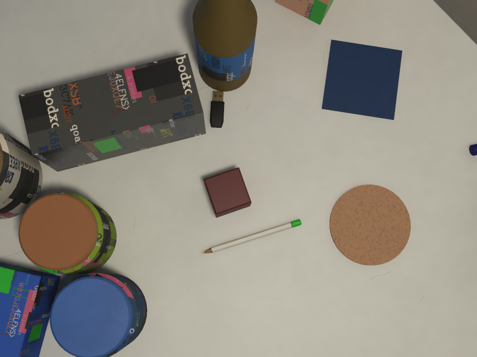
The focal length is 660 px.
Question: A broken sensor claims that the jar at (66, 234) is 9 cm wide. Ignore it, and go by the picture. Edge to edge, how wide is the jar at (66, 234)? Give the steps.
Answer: Depth ≈ 61.3 cm
Opposite edges: (67, 192), (67, 273)
Size in the image = 273 − 192 = 81 px
True size = depth × size in the image / focal length = 61.3 × 81 / 660 = 7.5 cm
